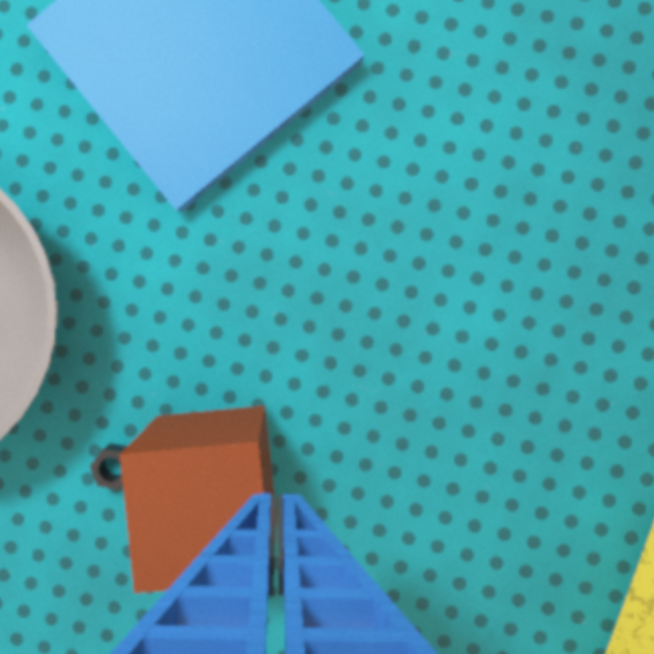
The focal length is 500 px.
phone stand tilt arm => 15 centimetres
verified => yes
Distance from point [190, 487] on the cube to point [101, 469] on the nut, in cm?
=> 6.5
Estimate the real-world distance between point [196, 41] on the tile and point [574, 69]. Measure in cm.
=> 16.2
